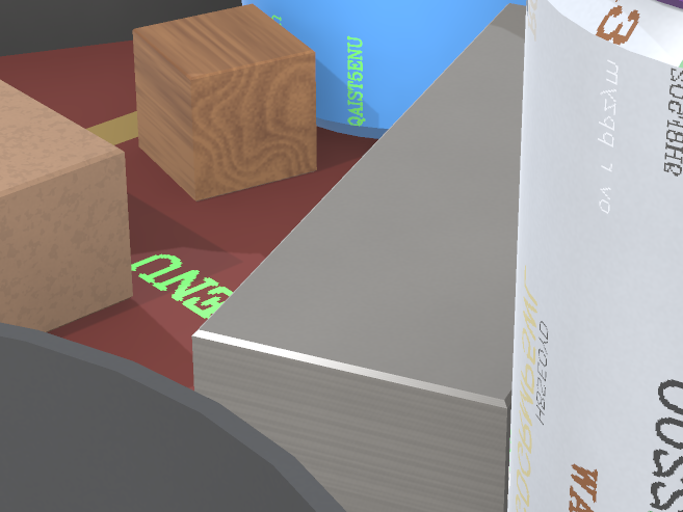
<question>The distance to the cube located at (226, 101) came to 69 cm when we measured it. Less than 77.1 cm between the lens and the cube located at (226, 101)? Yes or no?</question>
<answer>Yes</answer>
